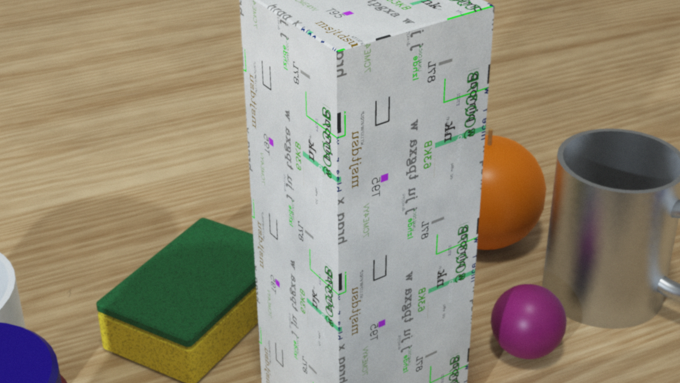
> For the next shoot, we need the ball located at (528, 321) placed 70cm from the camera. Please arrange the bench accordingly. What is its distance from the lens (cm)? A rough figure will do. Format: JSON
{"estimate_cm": 57}
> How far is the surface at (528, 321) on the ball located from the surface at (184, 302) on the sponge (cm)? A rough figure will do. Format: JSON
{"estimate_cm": 18}
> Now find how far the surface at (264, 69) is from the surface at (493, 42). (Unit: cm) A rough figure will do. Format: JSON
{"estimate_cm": 51}
